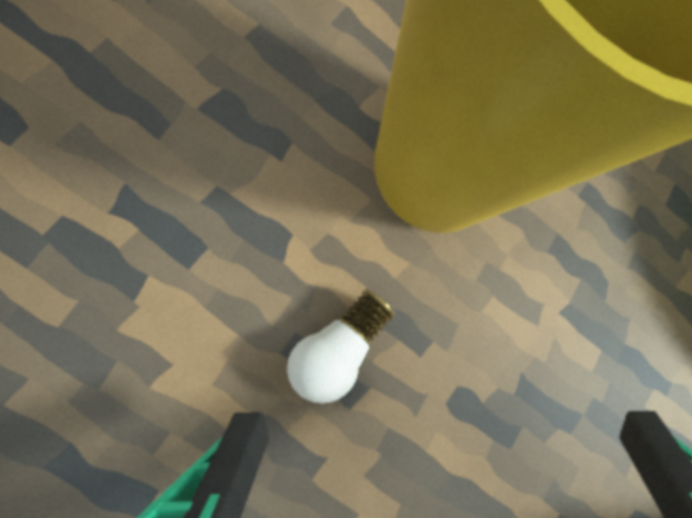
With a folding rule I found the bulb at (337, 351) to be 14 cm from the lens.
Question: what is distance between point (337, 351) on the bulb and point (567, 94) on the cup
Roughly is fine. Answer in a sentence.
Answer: The Euclidean distance from point (337, 351) on the bulb to point (567, 94) on the cup measures 10 cm.

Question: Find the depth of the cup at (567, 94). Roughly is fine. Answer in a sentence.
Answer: In camera coordinates, the cup at (567, 94) has a depth of 6 cm.

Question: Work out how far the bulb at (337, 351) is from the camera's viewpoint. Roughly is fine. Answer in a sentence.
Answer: The distance between the lens and the bulb at (337, 351) is 14 cm.

